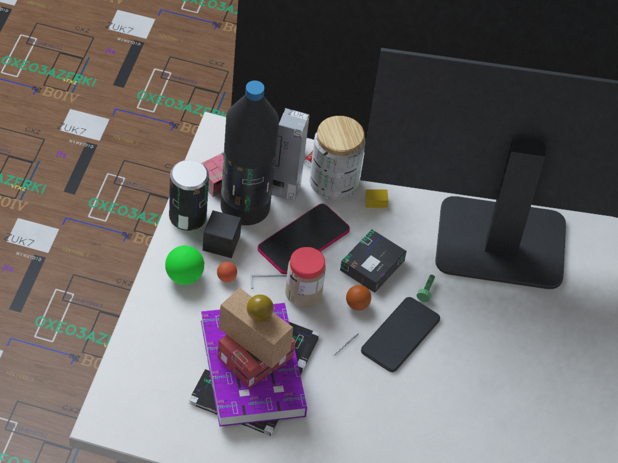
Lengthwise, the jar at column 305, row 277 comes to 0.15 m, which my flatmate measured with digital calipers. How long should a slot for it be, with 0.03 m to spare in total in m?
0.18
